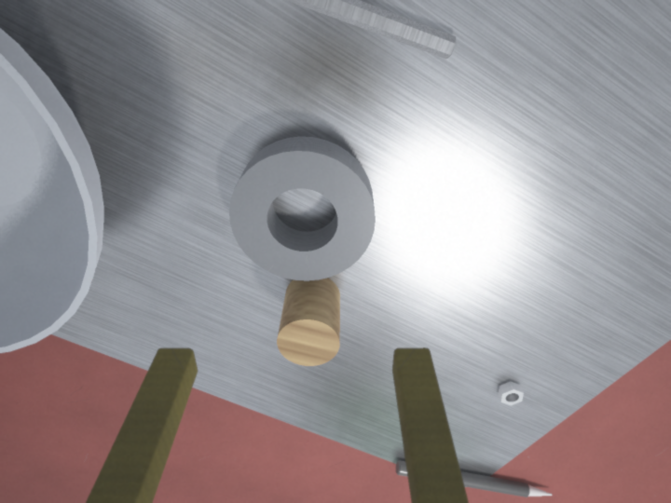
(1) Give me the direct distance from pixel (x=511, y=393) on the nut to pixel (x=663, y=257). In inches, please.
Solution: 4.6 inches.
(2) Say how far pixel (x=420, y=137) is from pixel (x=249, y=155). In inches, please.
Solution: 3.1 inches.
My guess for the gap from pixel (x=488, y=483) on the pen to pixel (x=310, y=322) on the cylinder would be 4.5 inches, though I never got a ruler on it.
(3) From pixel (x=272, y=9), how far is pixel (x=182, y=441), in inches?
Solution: 11.2 inches.
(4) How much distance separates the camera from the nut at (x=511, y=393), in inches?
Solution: 11.3 inches.
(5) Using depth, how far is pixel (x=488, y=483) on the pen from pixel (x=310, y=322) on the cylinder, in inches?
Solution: 8.5 inches.
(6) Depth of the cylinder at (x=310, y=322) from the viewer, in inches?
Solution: 8.3 inches.
